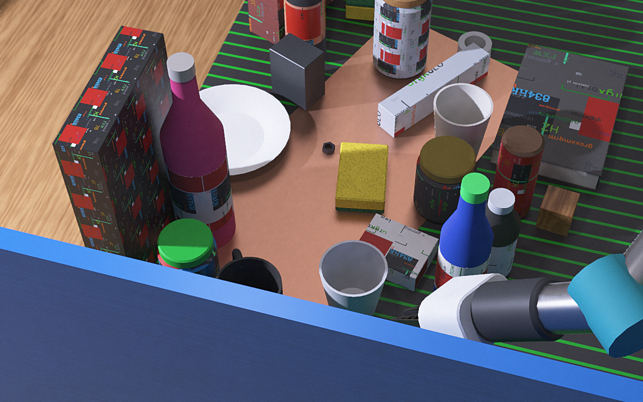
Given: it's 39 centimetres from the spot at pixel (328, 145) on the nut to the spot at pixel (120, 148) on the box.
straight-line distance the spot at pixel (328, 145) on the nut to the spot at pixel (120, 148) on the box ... 39 centimetres.
